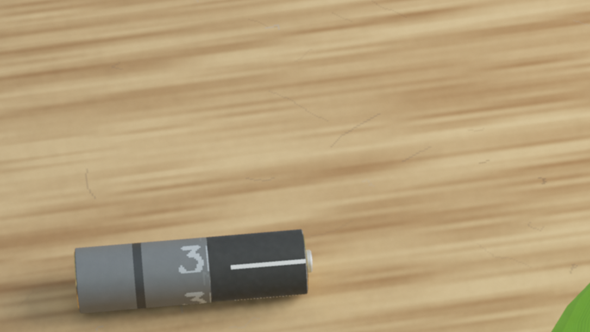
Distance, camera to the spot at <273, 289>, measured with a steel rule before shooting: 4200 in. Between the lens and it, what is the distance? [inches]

4200 in can't be right. It looks like about 20.3 in.

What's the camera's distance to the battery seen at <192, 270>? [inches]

20.2 in

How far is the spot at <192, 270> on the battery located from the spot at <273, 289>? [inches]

0.7 in

